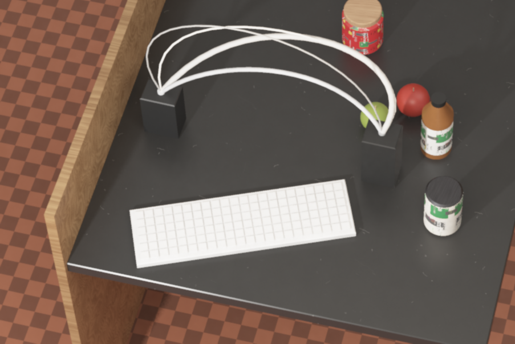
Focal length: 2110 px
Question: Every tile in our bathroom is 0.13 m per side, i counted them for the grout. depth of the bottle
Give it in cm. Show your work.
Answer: True size ≈ 6.1 cm
Opposite edges: (421, 124), (452, 126)
Size in pixels = √((452 − 421)² + (126 − 124)²) = 31 px
Depth = focal length × true size / size in pixels = 2110 × 6.1 / 31 = 415.2 cm
